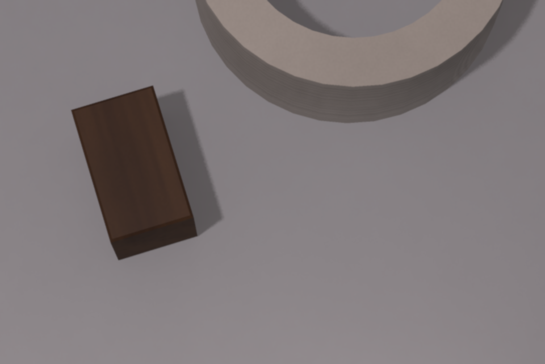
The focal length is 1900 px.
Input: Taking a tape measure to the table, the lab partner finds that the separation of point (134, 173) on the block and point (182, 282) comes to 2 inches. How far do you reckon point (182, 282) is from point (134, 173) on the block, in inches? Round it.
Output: 2 inches
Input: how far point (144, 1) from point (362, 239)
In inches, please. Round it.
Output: ~5 inches
